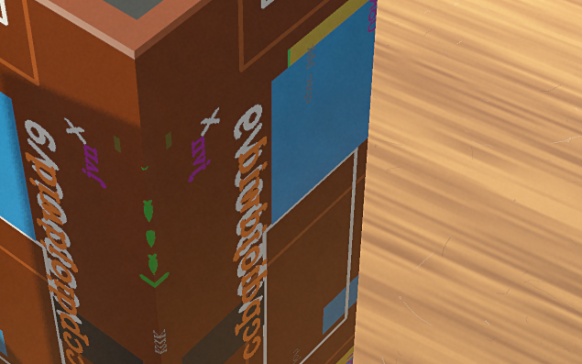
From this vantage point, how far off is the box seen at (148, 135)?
255 mm.
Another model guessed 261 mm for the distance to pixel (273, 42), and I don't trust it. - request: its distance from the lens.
274 mm.
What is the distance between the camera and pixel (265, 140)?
290 mm.
